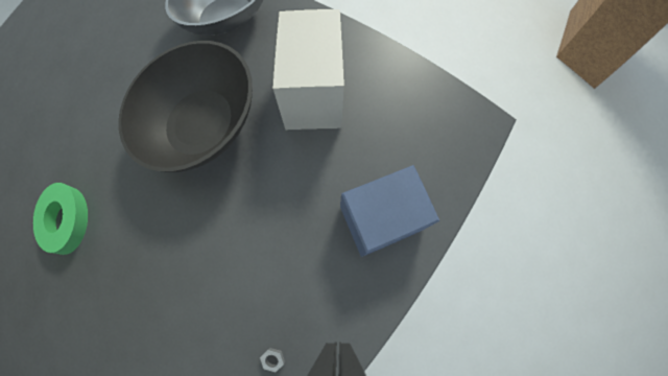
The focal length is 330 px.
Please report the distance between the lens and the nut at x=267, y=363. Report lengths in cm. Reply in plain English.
Close to 22 cm.
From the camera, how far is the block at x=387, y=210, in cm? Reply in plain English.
Looks like 21.3 cm.
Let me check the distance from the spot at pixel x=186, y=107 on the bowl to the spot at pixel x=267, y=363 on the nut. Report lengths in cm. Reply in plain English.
My estimate is 23.5 cm.
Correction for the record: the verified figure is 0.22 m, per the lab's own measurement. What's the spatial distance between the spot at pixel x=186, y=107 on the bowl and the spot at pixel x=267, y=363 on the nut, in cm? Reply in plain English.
No need to estimate: it's 22 cm.
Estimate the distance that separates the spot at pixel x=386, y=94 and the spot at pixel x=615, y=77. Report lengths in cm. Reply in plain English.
142 cm
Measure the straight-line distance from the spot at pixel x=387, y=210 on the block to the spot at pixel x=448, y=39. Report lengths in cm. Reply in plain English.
It comes to 100.3 cm.
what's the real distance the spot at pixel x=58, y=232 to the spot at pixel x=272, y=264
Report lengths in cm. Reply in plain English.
20.1 cm
